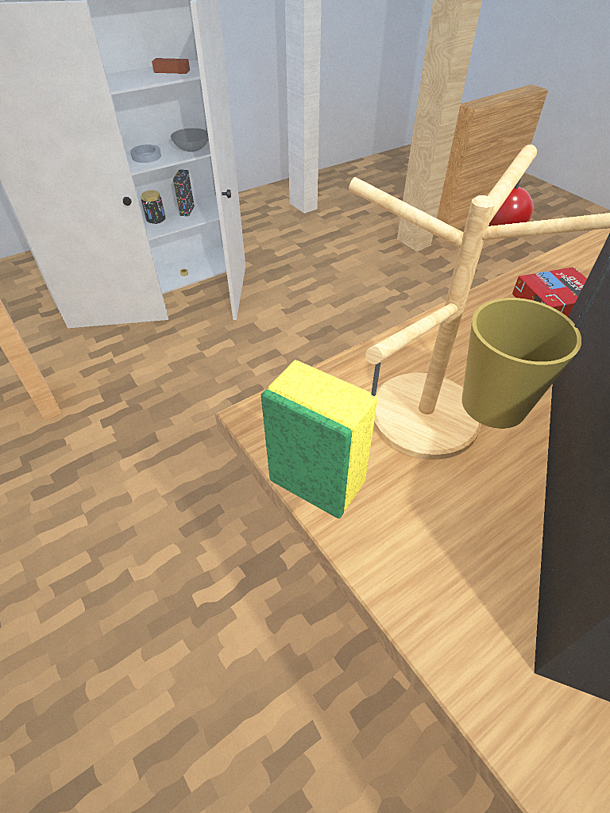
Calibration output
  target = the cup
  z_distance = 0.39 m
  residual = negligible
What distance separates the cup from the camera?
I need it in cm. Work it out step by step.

Distance from the camera ≈ 39.0 cm (given)
No estimate is needed, so the answer is 39.0 cm.
